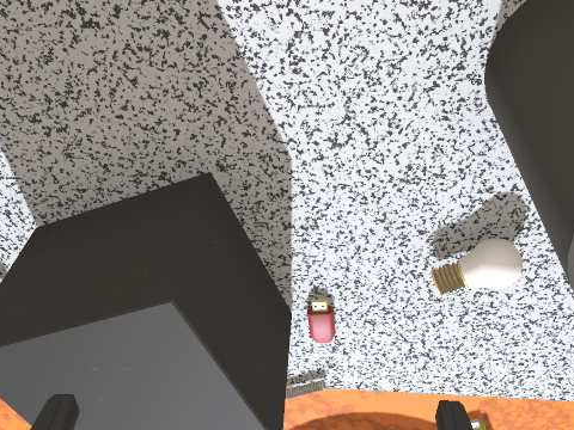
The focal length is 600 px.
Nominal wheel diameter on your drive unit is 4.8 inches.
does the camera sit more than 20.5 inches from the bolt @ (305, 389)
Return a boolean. false
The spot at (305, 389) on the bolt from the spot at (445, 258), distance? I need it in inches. 4.8 inches
